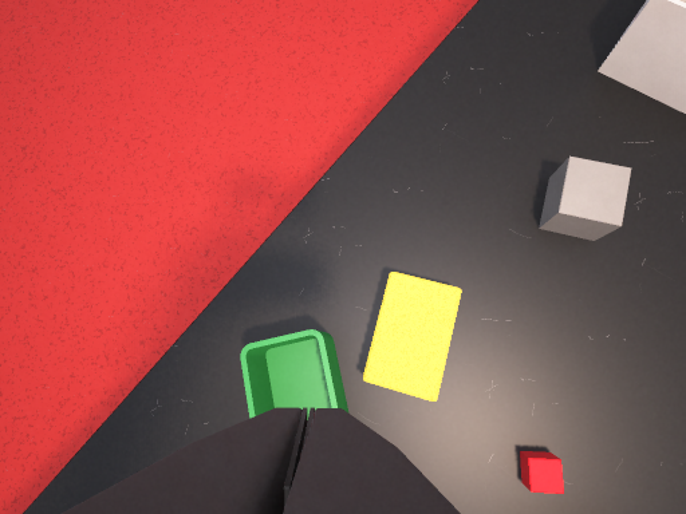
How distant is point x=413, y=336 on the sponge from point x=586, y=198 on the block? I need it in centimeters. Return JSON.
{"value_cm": 17.8}

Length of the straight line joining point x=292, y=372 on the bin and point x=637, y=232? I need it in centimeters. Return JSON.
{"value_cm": 33.2}

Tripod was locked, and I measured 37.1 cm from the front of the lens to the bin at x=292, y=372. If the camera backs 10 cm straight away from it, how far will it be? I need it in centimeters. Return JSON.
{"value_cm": 47.1}

